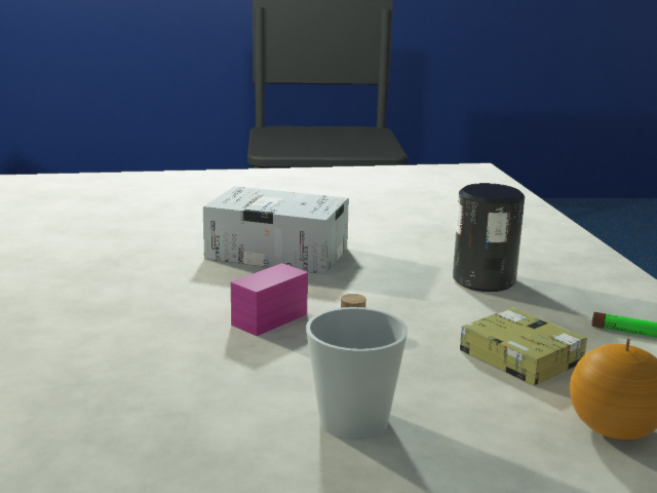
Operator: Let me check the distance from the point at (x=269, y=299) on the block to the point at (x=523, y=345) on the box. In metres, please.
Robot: I get 0.25 m.
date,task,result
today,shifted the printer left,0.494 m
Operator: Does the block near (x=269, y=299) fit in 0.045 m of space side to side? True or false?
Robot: false
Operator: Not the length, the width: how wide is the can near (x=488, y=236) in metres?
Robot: Somewhere near 0.071 m.
